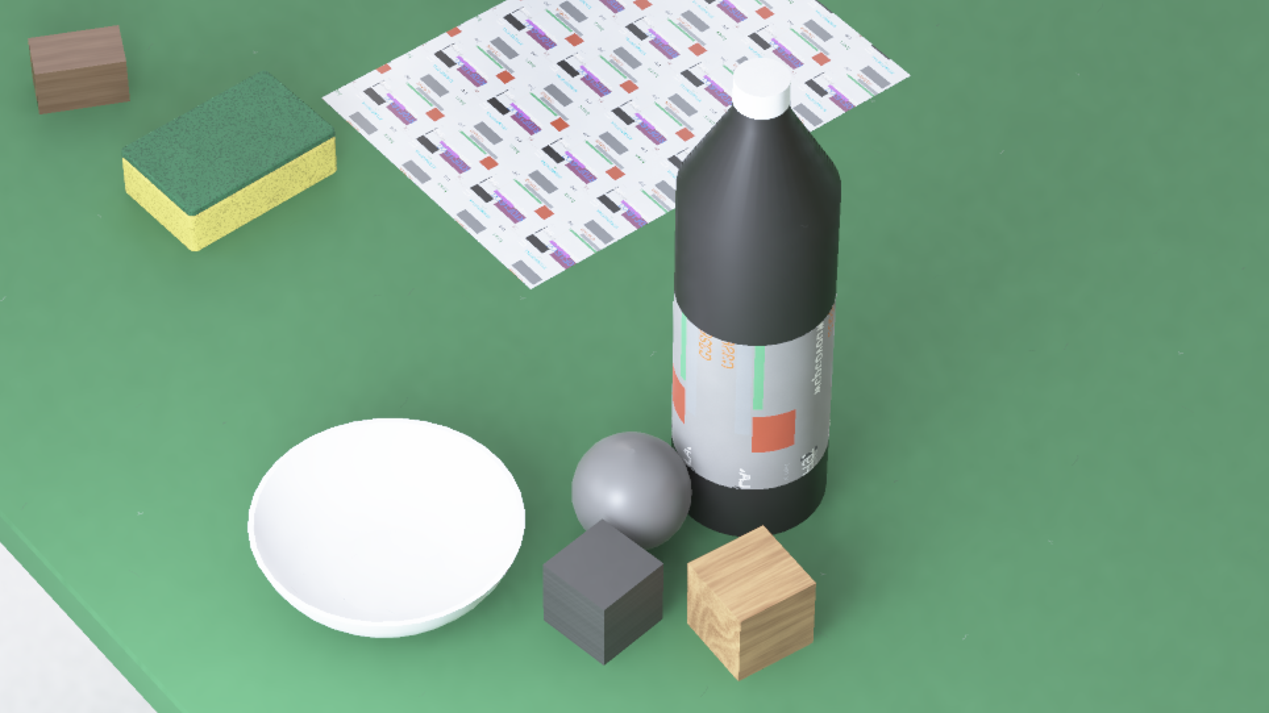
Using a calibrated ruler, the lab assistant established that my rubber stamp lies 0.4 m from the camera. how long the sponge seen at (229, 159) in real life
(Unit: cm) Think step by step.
Depth: about 275.9 cm
Edge pixels: (145, 208), (314, 111)
Apparent size = sqrt((314 - 145)^2 + (208 - 111)^2) = 195 px
Focal length: about 4600 px
Actual size = depth * apparent size / focal length = 275.9 * 195 / 4600 = 11.7 cm
